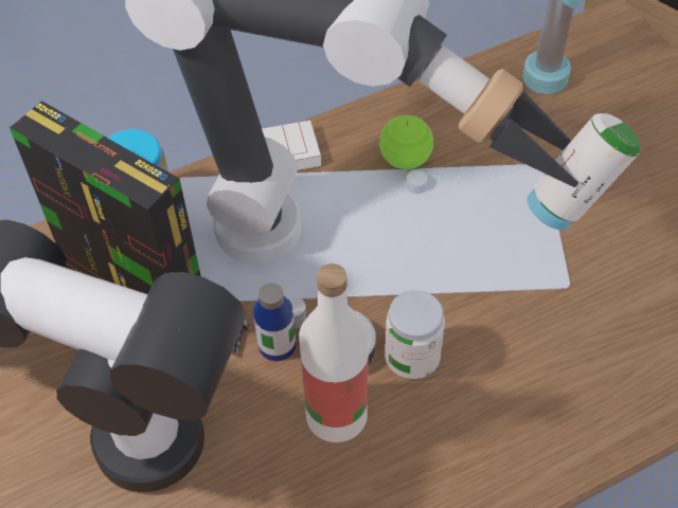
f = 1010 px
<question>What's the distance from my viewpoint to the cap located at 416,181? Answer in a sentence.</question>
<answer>It's roughly 145.1 cm from the lens.</answer>
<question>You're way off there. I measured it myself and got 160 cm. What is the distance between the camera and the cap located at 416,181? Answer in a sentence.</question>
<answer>It's 160 cm.</answer>
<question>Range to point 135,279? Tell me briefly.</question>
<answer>138.7 cm from the camera.</answer>
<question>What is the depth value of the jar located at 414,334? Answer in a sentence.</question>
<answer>The camera is 132.3 cm from the jar located at 414,334.</answer>
